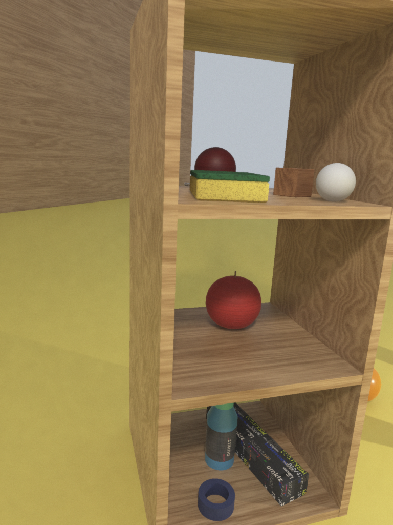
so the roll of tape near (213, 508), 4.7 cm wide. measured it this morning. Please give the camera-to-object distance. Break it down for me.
Physical size = 4.7 cm (as stated)
Endpoints: (198, 498), (234, 500)
Size in pixels = sqrt((234 - 198)^2 + (500 - 498)^2) = 36 px
Focal length: about 390 px
Distance = focal length * physical size / size in pixels = 390 * 4.7 / 36 = 50.9 cm
